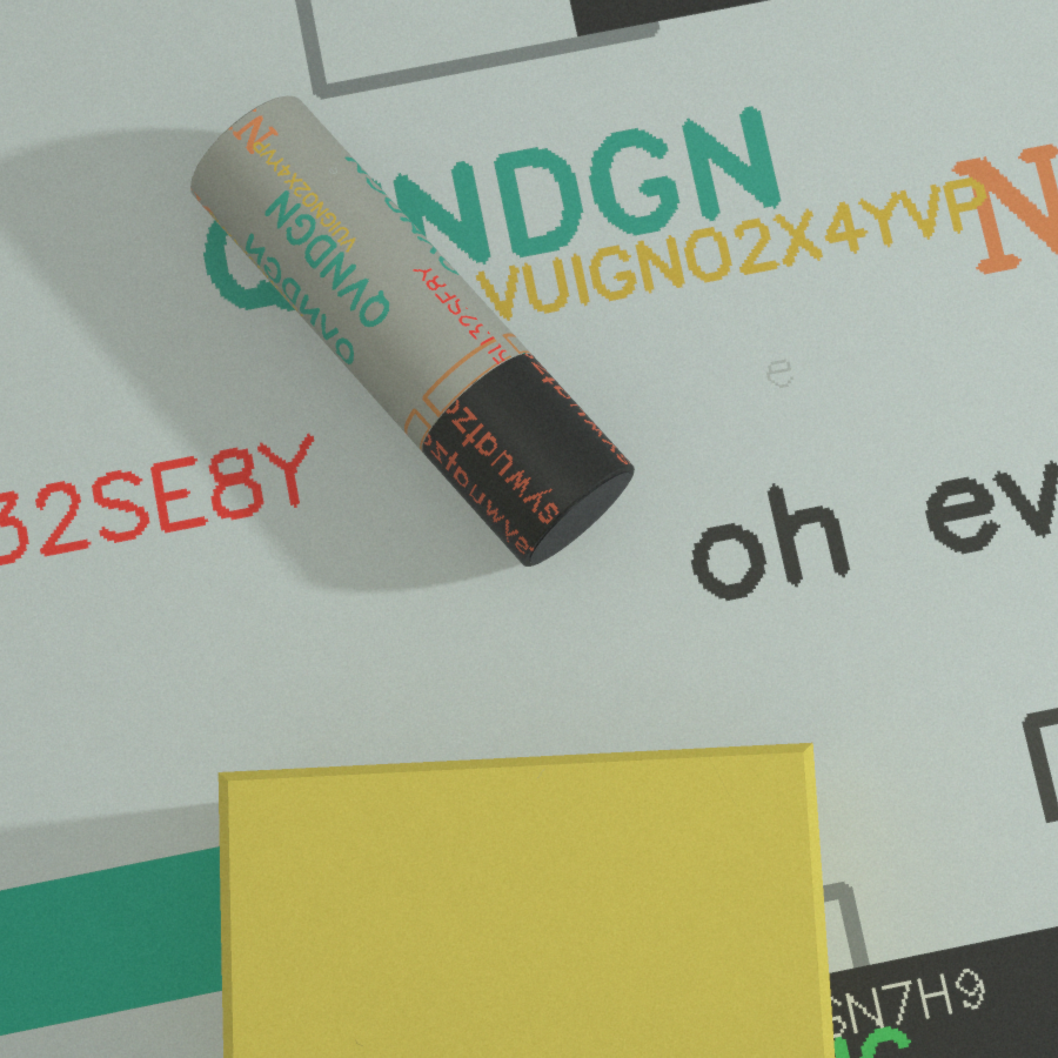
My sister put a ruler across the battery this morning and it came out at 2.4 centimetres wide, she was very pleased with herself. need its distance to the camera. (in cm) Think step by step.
Actual span = 2.4 cm (as stated)
Edges: (355, 376), (462, 278)
Span in the image = sqrt((462 - 355)^2 + (376 - 278)^2) = 145 px
Focal length ≈ 2840 px
Distance from the camera = focal length * actual span / span in the image = 2840 * 2.4 / 145 = 47.0 cm
